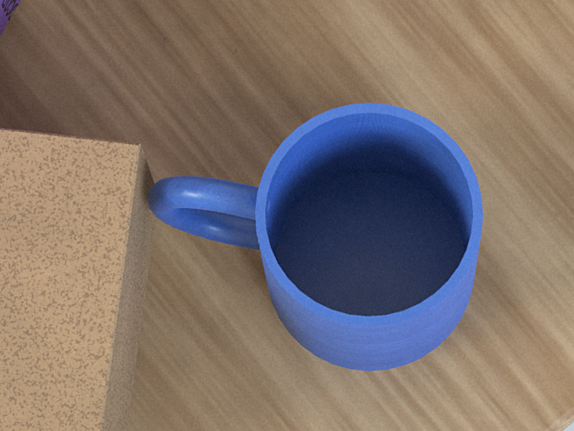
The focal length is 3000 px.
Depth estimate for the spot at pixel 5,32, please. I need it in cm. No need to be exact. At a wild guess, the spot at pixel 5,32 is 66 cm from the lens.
100

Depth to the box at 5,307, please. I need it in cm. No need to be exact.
91

